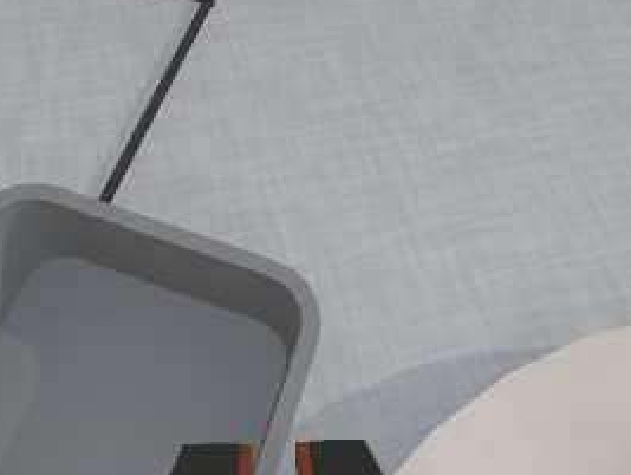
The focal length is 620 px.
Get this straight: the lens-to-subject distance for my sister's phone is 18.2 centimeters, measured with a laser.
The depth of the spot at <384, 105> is 18.3 centimeters.
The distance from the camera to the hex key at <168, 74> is 17.4 centimeters.
